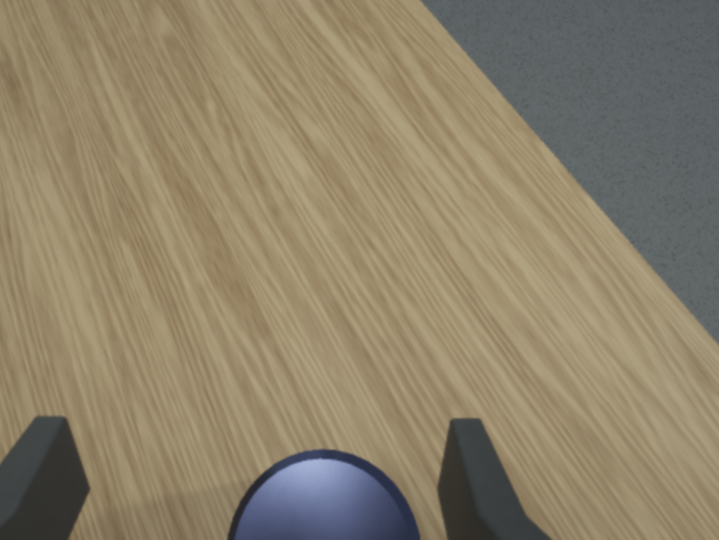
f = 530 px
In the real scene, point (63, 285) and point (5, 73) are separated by 8.6 inches, point to point.
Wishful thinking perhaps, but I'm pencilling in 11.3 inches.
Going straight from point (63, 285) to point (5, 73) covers 8.6 inches.
